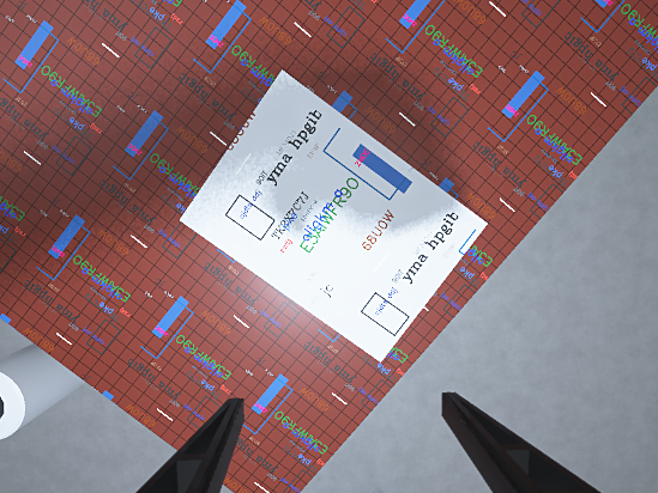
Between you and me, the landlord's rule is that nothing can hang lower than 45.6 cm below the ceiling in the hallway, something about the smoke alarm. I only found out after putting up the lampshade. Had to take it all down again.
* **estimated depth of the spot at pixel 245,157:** 35.2 cm
